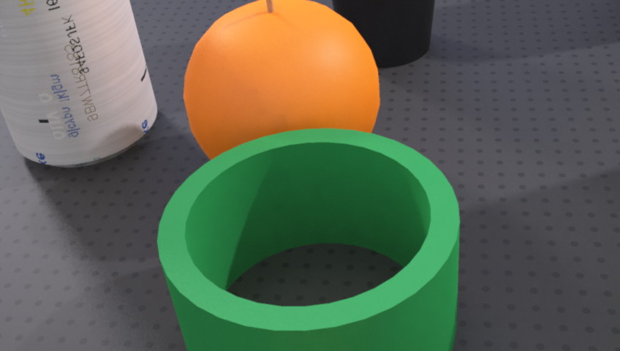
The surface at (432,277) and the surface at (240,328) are 5.4 centimetres apart.
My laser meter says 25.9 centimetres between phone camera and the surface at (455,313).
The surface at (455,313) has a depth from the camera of 25.9 centimetres.
